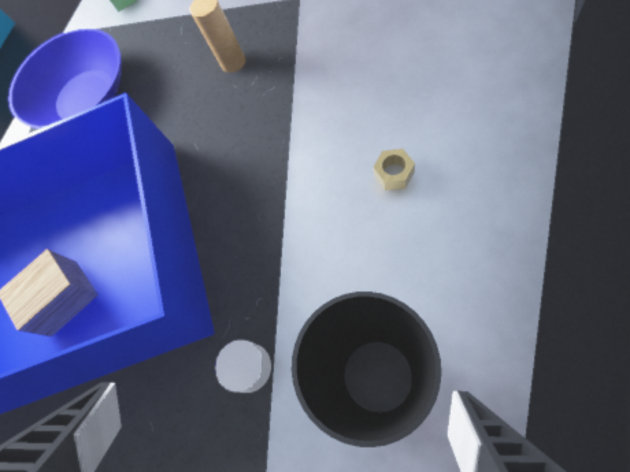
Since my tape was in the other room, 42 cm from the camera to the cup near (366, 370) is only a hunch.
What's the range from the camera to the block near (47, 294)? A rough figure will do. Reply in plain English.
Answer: The distance from the camera to the block near (47, 294) is 38 cm.
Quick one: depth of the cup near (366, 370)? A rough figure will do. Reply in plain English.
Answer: The range from the camera to the cup near (366, 370) is 34 cm.
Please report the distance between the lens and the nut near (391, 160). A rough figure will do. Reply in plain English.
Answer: Along the camera's viewing axis, the nut near (391, 160) is 40 cm out.
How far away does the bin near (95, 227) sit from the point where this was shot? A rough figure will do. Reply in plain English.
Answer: The distance between the lens and the bin near (95, 227) is 45 cm.
